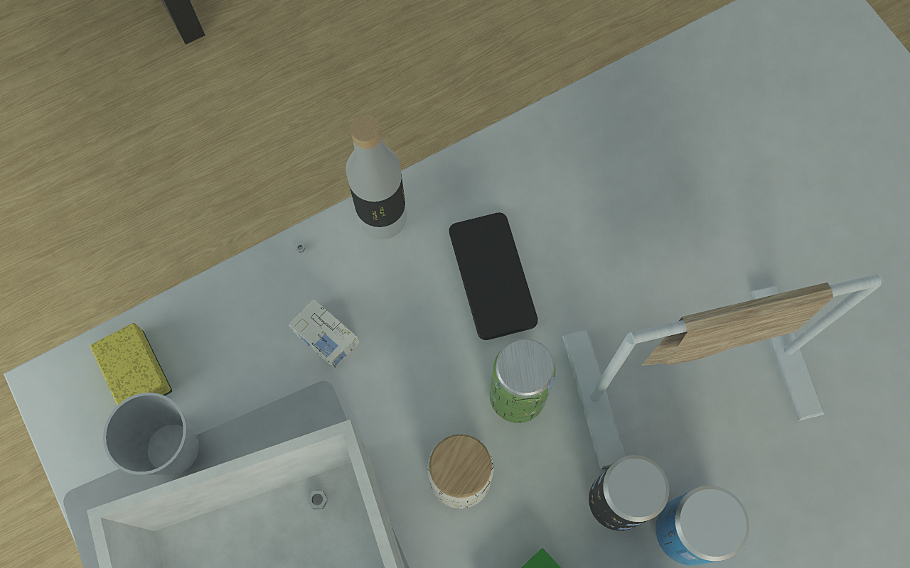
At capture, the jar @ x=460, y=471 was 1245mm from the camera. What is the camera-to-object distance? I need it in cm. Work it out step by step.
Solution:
Depth ≈ 124.5 cm (your figure)
There's nothing to calculate: the depth is 124.5 cm.
